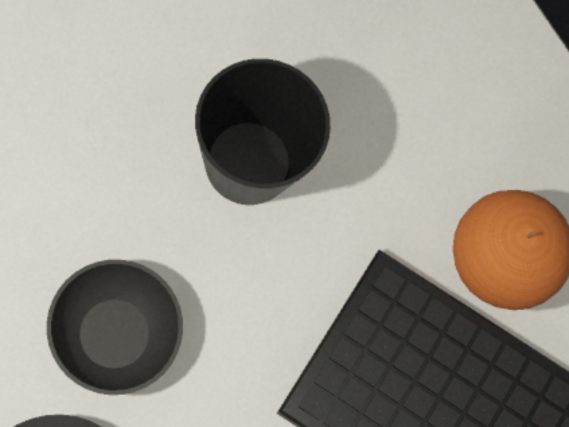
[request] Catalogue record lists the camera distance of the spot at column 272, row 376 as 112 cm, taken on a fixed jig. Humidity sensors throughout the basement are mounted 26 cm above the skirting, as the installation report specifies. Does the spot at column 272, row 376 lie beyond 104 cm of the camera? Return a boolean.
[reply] True
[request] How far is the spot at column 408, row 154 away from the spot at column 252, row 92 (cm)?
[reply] 14 cm
